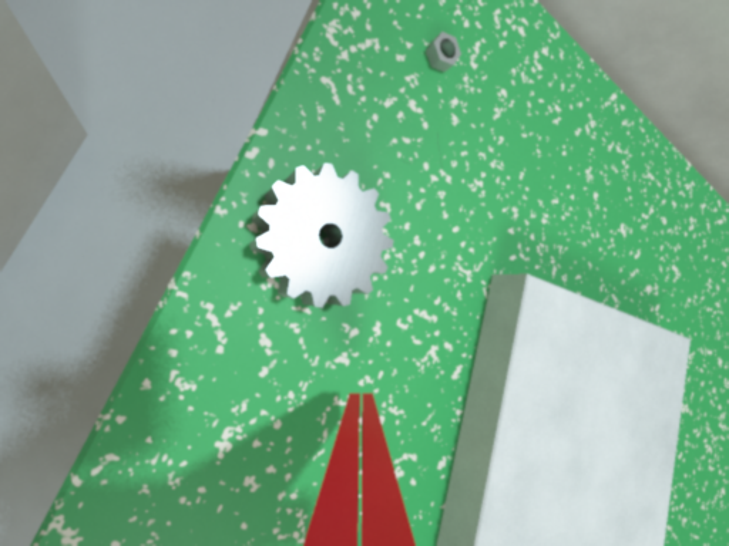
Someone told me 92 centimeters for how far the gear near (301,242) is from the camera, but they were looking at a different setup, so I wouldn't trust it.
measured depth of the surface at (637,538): 20 centimeters.
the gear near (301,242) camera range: 13 centimeters.
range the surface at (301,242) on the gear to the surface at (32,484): 105 centimeters.
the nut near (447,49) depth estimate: 18 centimeters.
